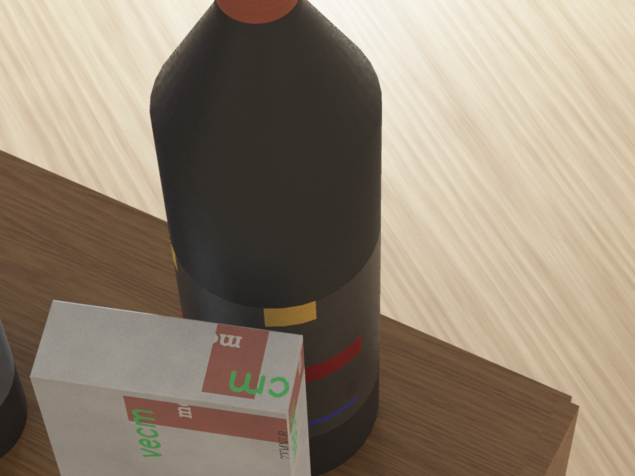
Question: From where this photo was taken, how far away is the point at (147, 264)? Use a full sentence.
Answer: The depth of the point at (147, 264) is 921 mm.

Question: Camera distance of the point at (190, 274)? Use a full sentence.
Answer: The point at (190, 274) has a depth from the camera of 731 mm.

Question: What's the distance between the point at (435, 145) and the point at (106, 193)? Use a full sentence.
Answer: In the real scene, the point at (435, 145) and the point at (106, 193) are separated by 289 mm, point to point.

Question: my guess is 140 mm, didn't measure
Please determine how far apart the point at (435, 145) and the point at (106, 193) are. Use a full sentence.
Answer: Measured in 3D, the distance from the point at (435, 145) to the point at (106, 193) is 289 mm.

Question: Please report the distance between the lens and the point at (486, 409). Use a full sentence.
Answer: The point at (486, 409) is at a depth of 871 mm.

